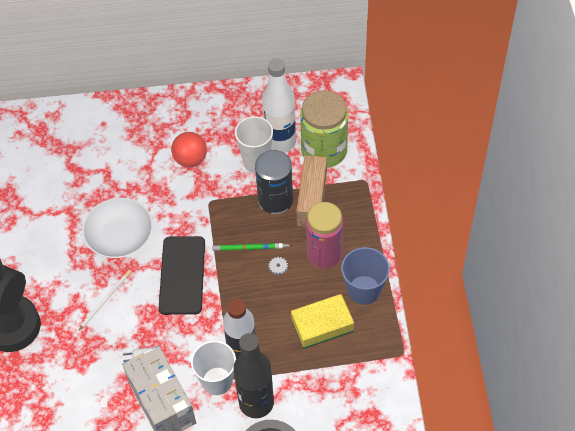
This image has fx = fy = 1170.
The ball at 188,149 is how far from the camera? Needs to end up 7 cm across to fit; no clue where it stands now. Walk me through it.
Real span ≈ 6.6 cm
Opposite edges: (176, 137), (201, 162)
Span in the image = √((201 - 176)² + (162 - 137)²) = 35 px
Depth = focal length × real span / span in the image = 1170 × 6.6 / 35 = 220.6 cm
